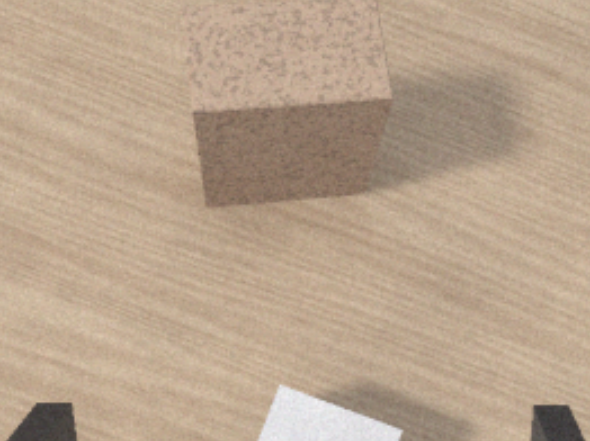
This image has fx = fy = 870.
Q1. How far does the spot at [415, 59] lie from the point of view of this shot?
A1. 43.5 centimeters

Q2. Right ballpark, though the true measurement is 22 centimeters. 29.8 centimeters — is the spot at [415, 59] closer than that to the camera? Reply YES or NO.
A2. YES

